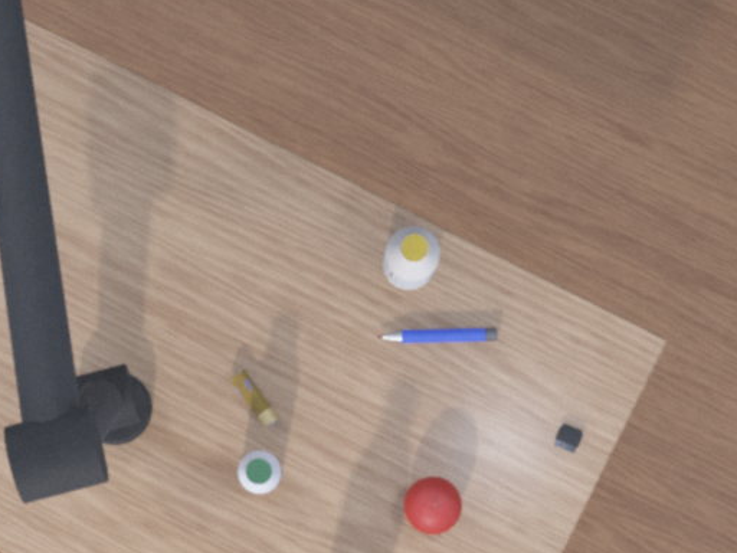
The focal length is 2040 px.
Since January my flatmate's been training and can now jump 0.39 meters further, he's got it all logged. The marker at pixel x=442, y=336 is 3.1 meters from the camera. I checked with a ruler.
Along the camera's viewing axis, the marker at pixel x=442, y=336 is 3.1 meters out.
